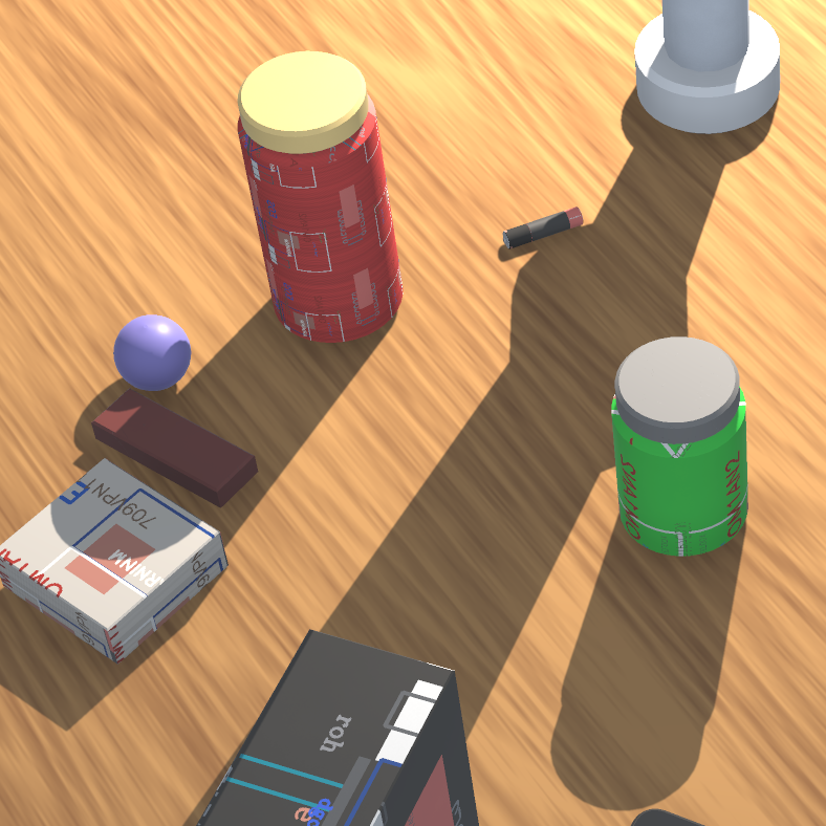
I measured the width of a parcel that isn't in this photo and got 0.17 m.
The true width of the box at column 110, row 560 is 0.08 m.
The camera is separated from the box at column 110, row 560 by 1.35 m.
